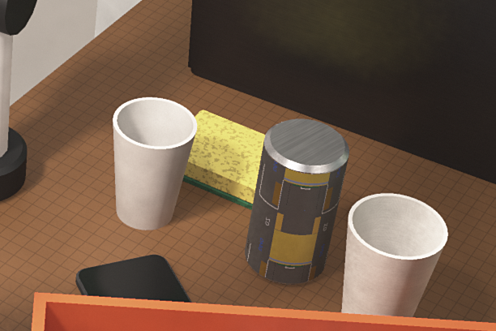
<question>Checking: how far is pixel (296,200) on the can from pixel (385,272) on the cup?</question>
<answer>~9 cm</answer>
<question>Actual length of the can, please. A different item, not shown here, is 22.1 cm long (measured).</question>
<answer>My estimate is 13.2 cm.</answer>
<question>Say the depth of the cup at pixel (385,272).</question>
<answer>117.3 cm.</answer>
